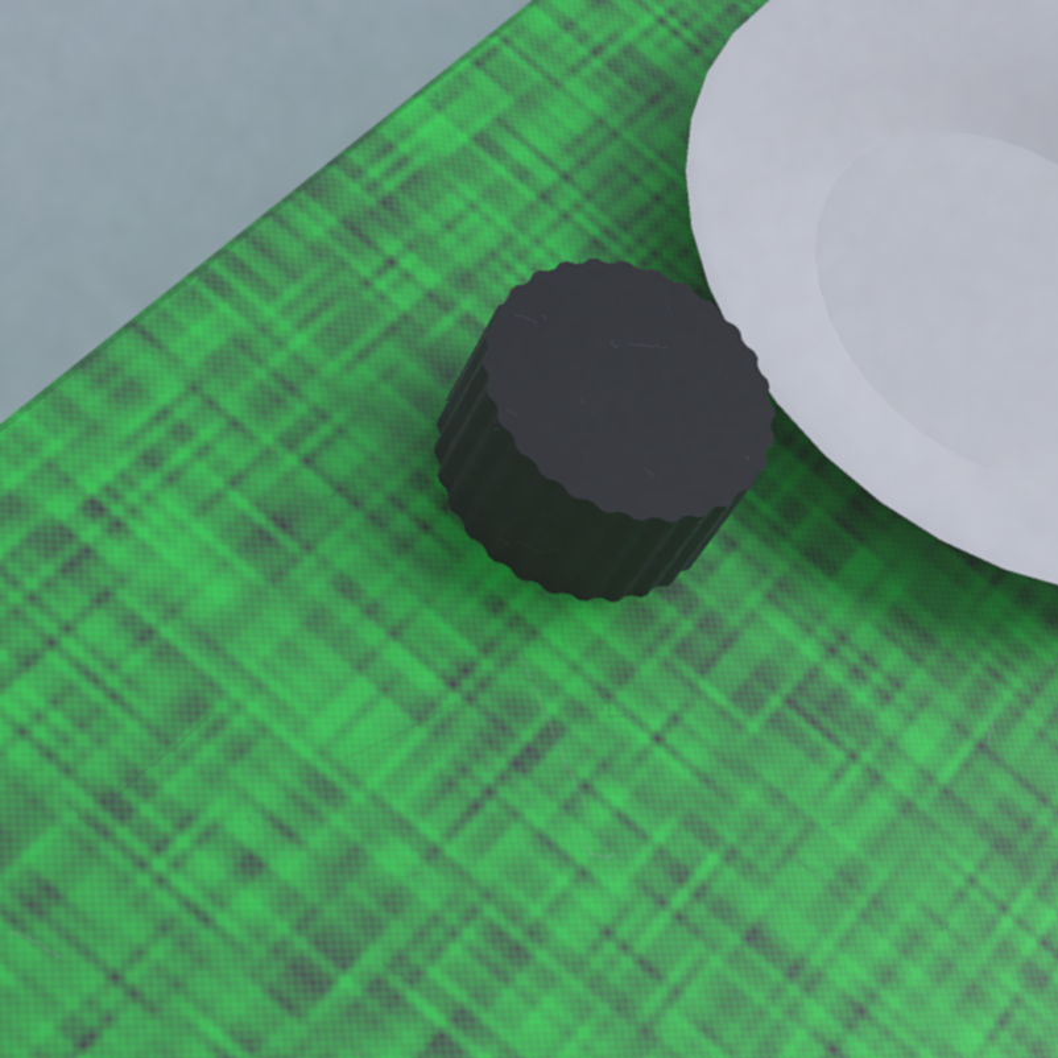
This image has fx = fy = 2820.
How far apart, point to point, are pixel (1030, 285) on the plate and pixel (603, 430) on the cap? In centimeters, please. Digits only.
13.8
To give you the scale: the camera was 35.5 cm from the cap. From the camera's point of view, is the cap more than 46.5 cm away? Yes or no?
No.
